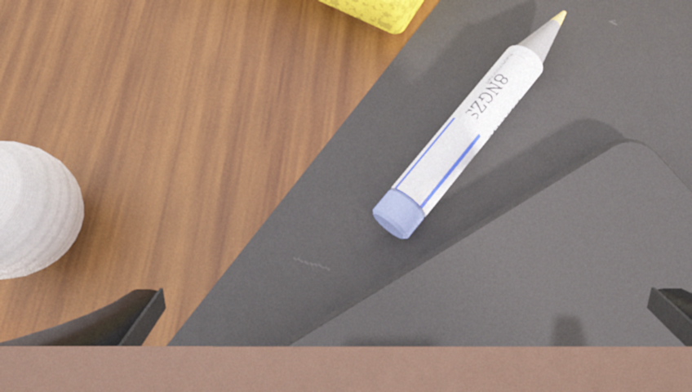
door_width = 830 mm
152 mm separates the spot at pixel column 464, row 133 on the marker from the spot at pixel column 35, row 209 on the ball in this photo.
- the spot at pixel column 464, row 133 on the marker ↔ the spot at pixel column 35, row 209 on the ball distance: 152 mm.
